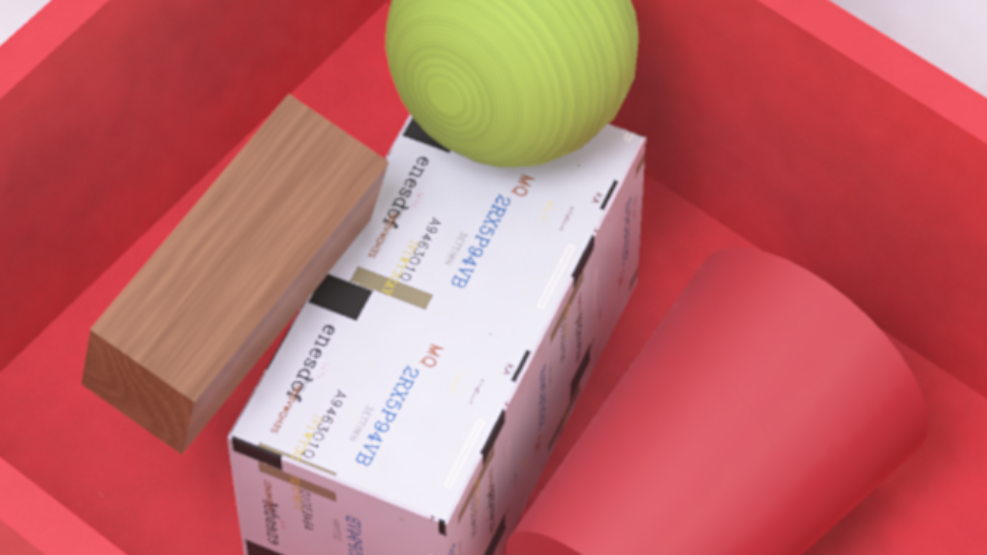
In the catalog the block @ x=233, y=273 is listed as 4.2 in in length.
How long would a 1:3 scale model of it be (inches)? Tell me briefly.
That would be 1.4 in.
